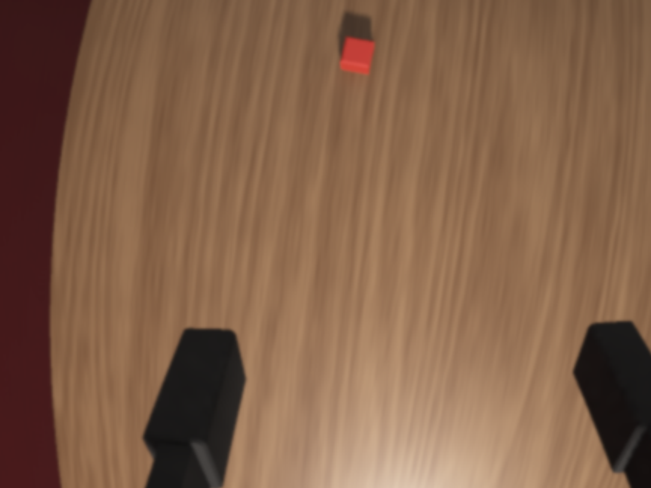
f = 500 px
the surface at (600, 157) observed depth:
13.5 in
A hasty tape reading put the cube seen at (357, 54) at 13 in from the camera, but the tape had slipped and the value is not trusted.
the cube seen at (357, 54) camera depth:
13.1 in
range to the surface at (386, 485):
14.7 in
